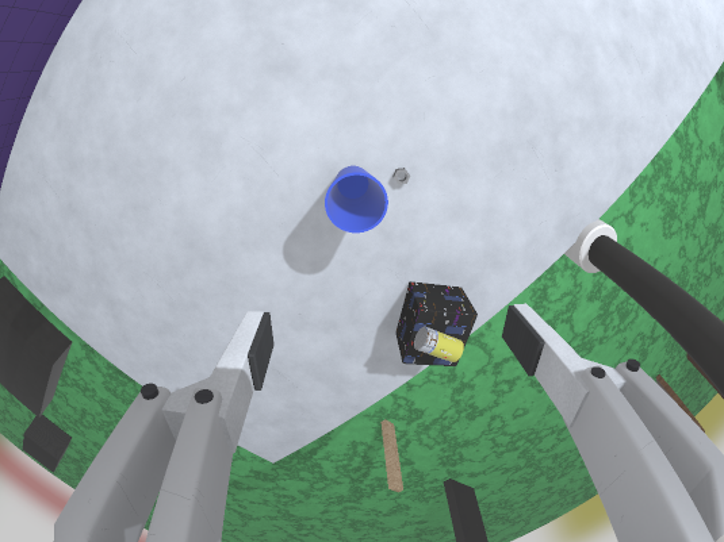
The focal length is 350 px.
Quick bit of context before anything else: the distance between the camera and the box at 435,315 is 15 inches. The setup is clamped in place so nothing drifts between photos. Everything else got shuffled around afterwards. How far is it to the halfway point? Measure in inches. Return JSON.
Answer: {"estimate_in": 7.5}
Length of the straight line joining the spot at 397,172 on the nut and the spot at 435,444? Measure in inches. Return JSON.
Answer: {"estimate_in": 60.9}
